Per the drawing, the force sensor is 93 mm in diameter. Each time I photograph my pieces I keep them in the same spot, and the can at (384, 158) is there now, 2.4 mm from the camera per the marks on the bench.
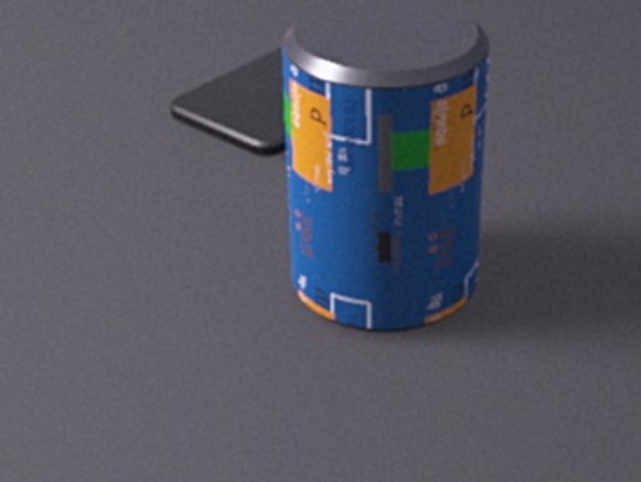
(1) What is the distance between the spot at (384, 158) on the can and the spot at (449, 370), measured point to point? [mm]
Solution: approximately 84 mm
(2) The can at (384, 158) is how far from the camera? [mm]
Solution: Roughly 432 mm. The 2.4 mm figure must have the wrong number or unit.
